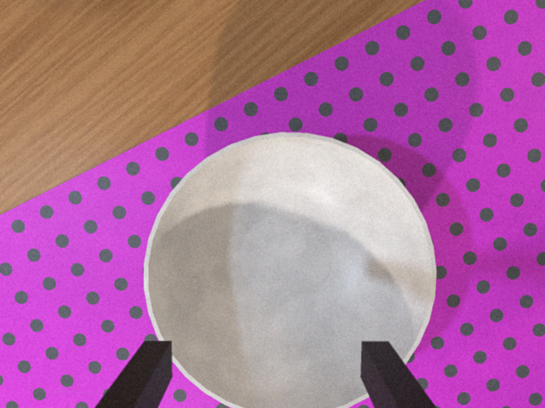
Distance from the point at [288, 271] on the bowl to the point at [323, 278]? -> 3.2 centimeters
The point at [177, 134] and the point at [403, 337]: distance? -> 24.1 centimeters
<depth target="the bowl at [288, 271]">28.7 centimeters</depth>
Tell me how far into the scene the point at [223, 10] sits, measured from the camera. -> 27.8 centimeters
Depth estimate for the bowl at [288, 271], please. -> 28.7 centimeters
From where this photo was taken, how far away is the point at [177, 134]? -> 28.4 centimeters
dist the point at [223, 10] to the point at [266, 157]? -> 13 centimeters
